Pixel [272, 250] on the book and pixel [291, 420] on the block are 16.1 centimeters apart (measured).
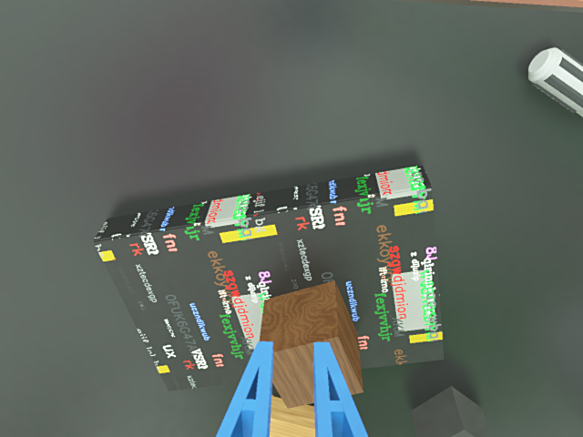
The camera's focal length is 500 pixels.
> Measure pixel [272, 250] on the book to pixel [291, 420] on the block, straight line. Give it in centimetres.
16.1 cm.
